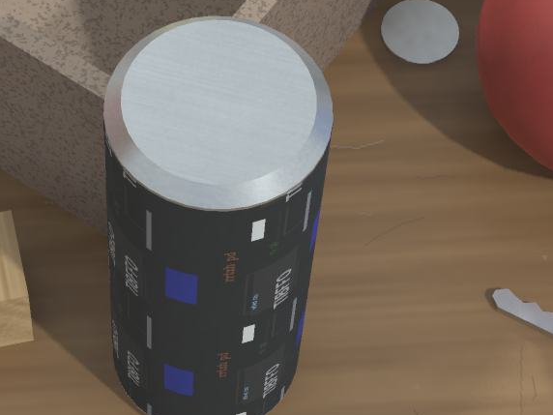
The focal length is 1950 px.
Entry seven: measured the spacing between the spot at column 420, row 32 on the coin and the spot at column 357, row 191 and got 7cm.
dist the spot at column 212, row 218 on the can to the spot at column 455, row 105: 21cm
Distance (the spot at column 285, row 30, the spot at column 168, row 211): 15cm
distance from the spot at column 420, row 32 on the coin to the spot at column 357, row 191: 7cm
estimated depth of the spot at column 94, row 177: 63cm
